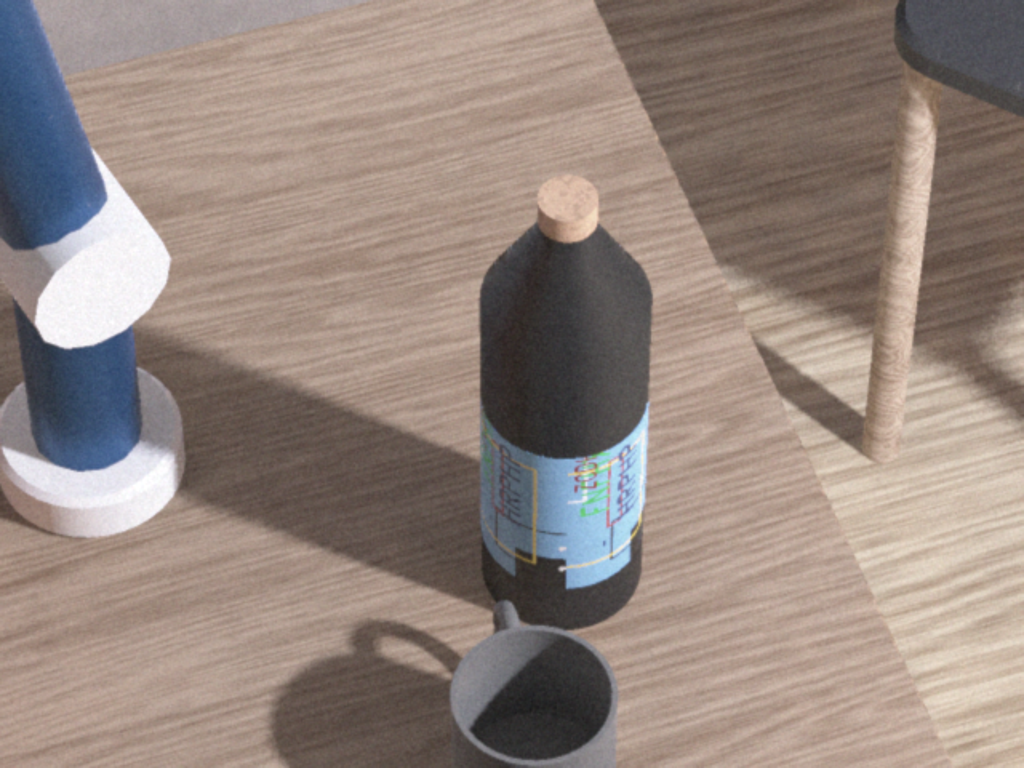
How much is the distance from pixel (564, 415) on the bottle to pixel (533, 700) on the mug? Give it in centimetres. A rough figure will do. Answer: 18 centimetres.
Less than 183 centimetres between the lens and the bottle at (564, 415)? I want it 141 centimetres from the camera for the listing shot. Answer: No.
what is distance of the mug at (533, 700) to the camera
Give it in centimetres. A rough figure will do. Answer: 233 centimetres.
